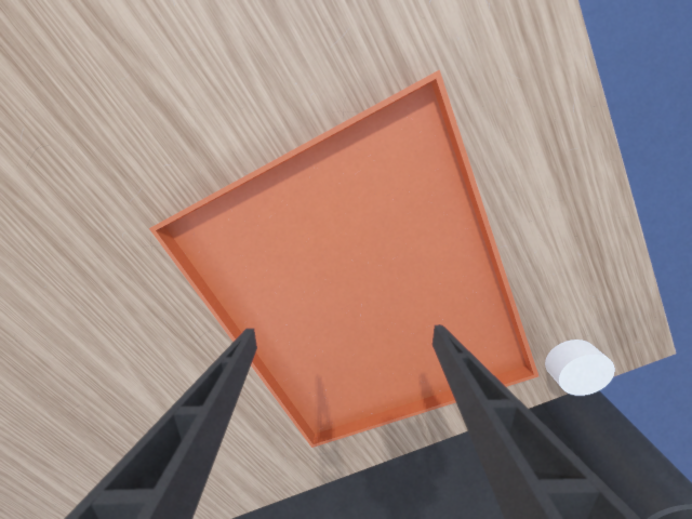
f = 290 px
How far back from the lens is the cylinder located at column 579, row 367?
25 centimeters

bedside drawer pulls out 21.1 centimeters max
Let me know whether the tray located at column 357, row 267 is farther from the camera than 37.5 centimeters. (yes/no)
no

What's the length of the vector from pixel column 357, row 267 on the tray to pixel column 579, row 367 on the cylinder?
21.2 centimeters

